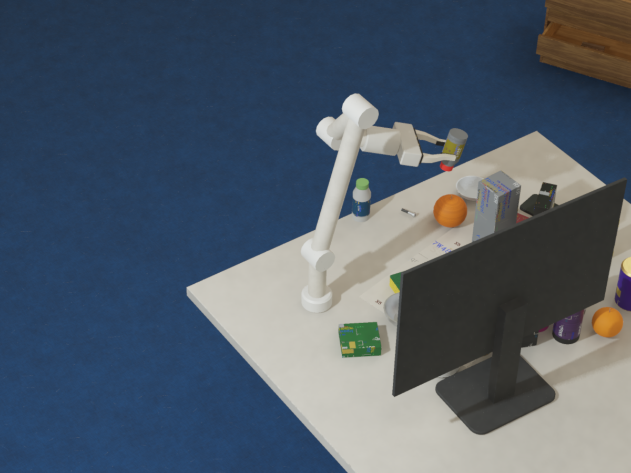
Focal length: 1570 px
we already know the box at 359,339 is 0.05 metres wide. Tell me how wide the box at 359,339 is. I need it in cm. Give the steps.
True size = 5.0 cm (your figure)
So the width is 5.0 cm.
